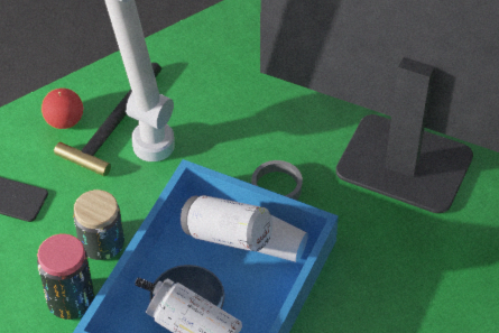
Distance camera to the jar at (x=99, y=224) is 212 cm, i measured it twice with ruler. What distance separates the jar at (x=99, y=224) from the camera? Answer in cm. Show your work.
Distance ≈ 212.0 cm, as given
Answer: 212.0 cm
